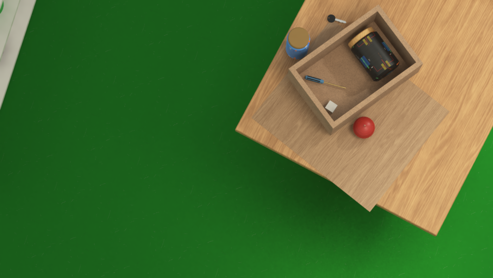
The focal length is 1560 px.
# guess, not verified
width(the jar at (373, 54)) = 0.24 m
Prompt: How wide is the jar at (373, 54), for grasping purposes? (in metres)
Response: 0.09

